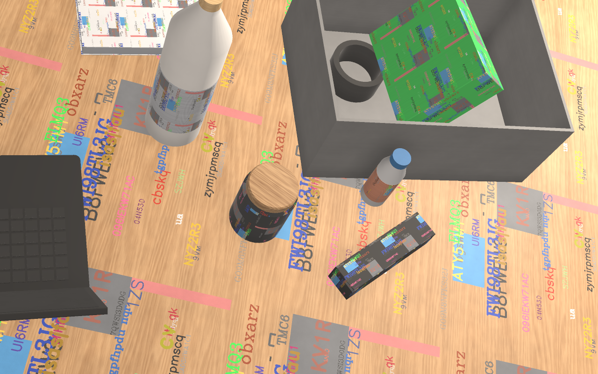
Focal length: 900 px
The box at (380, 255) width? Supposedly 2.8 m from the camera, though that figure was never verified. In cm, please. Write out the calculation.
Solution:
Distance: about 137.1 cm
Opposite edges: (372, 241), (391, 268)
Apparent span = sqrt((391 - 372)^2 + (268 - 241)^2) = 33 px
True span = distance * apparent span / focal length = 137.1 * 33 / 900 = 5.0 cm
